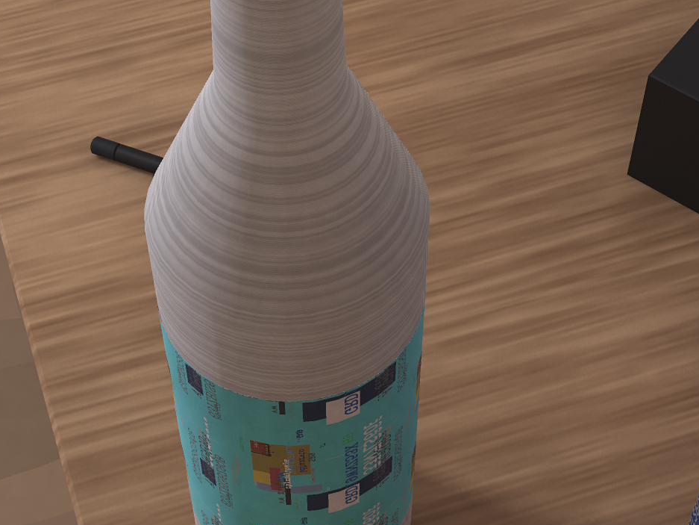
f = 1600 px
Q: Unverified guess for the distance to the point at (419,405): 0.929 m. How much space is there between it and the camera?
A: Roughly 0.607 m from the viewpoint.
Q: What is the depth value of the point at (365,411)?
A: Maybe 0.449 m.
